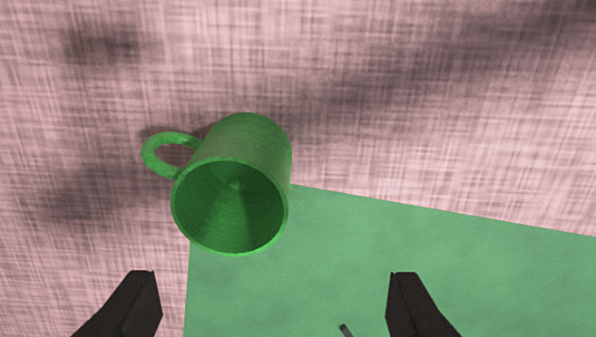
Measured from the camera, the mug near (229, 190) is 32.1 centimetres away.
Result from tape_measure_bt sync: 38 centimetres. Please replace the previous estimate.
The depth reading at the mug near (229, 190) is 38 centimetres.
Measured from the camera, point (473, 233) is 41.8 centimetres away.
